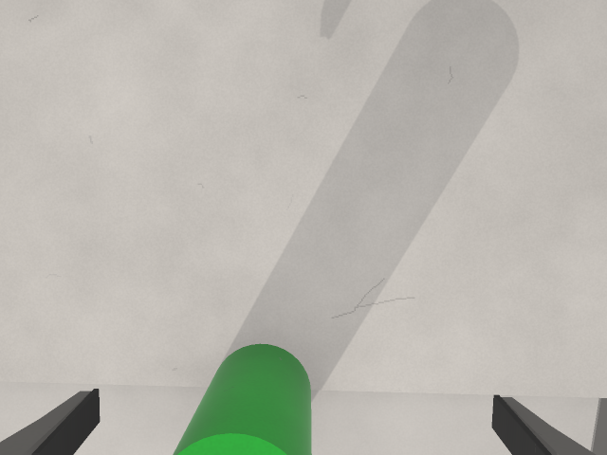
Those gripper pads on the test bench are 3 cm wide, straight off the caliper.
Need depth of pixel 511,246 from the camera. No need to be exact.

~19 cm.

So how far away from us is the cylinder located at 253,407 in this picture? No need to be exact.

~13 cm.

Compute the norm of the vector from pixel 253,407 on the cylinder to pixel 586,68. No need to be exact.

~16 cm.

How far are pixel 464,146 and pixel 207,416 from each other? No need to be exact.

~12 cm.

